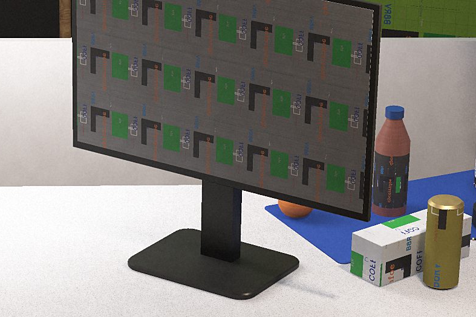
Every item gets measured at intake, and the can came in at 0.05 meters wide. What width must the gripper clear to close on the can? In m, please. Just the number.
0.05
